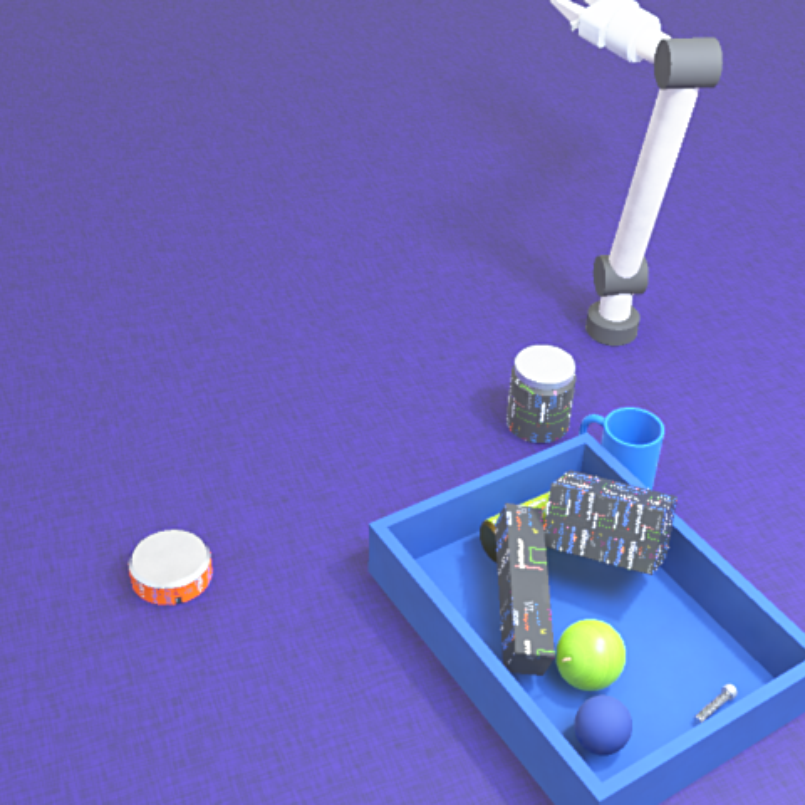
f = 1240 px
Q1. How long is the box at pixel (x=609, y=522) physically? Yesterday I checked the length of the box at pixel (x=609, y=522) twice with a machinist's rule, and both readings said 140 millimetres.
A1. 140 millimetres end to end.

